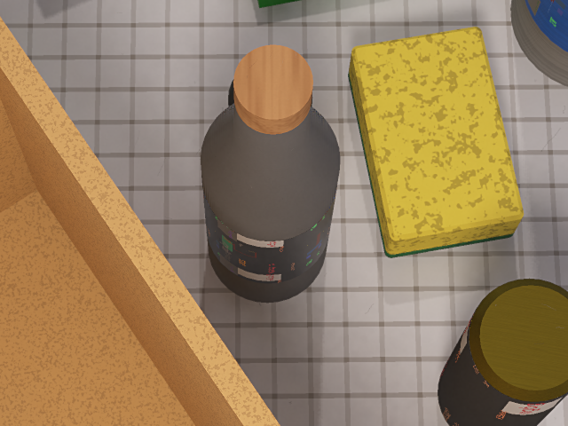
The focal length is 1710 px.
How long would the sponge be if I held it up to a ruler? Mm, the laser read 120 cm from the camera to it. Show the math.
Depth: about 120.0 cm (given)
Endpoints: (413, 36), (456, 246)
Size in the image = sqrt((456 - 413)^2 + (246 - 36)^2) = 214 px
Physical size = depth * size in the image / focal length = 120.0 * 214 / 1710 = 15.0 cm
